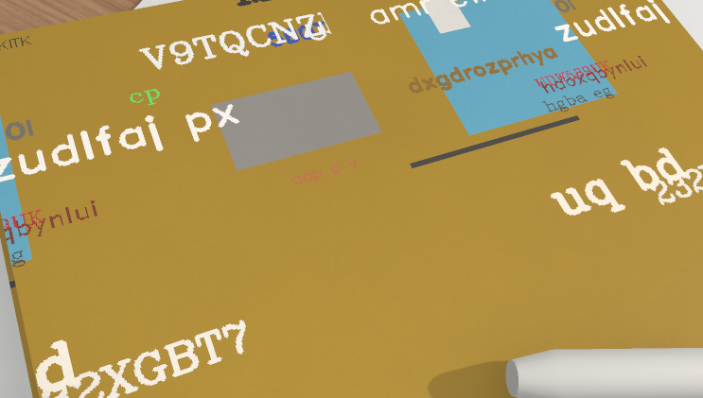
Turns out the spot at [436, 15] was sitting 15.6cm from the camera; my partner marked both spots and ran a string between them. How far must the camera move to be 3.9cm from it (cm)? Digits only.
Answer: 11.7
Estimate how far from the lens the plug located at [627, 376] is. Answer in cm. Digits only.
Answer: 11
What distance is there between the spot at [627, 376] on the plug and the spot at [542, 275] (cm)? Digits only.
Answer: 2.3
